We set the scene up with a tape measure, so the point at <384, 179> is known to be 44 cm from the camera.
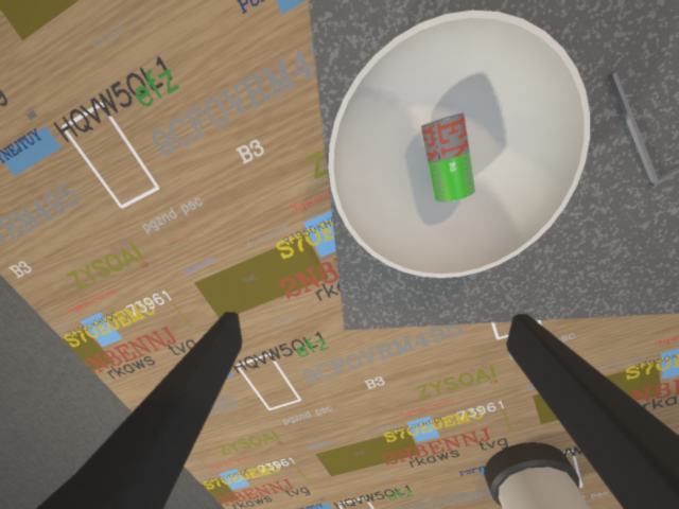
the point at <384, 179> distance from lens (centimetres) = 44
